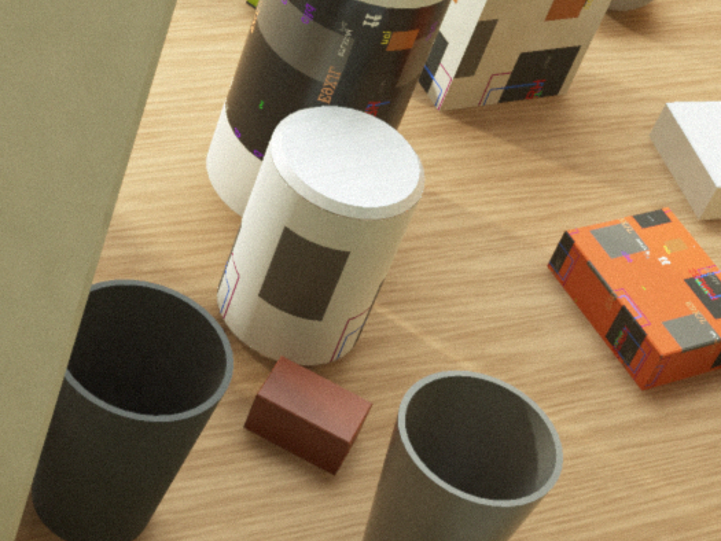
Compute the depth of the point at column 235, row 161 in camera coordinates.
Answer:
1088 millimetres
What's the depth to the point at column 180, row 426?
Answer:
862 millimetres
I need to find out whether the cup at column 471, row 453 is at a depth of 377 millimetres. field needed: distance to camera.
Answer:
962 millimetres
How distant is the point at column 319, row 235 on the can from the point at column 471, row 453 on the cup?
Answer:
120 millimetres
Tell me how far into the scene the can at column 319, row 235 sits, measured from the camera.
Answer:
974 millimetres
